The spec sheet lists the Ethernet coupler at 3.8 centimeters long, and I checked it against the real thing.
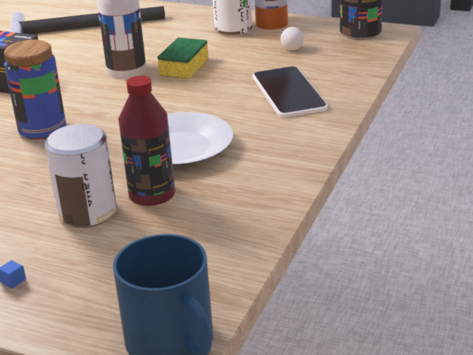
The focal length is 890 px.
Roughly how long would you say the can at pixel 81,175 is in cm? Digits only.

12.6

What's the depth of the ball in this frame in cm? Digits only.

150.7

